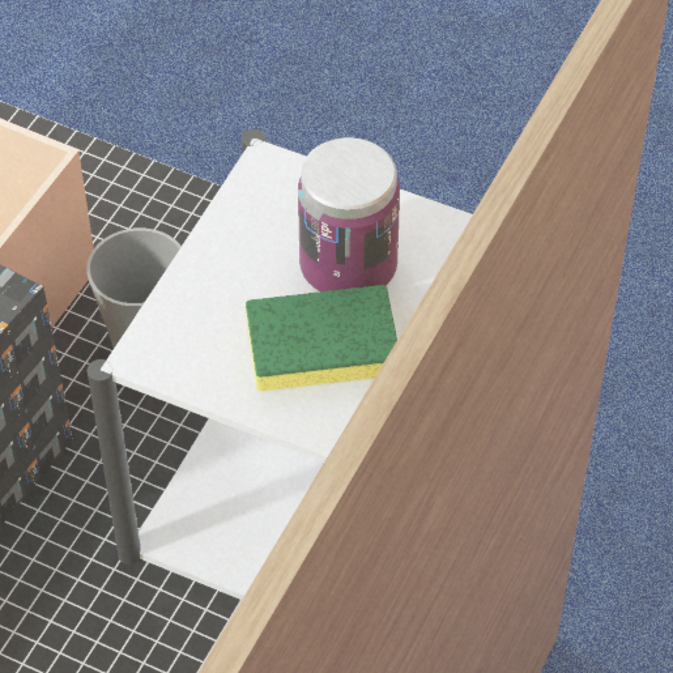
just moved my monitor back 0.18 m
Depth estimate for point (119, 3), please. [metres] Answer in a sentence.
In camera coordinates, point (119, 3) has a depth of 3.08 m.
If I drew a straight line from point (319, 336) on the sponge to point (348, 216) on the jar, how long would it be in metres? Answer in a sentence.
The distance from point (319, 336) on the sponge to point (348, 216) on the jar is 0.1 m.
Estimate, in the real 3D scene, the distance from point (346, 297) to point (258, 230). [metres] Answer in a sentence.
Going straight from point (346, 297) to point (258, 230) covers 0.12 m.
